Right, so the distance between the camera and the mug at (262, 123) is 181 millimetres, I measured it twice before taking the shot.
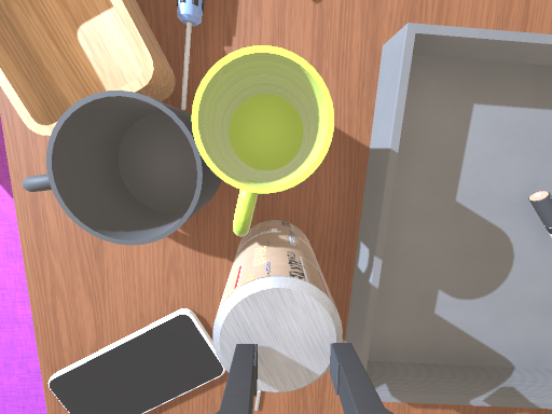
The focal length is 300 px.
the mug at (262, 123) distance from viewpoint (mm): 181
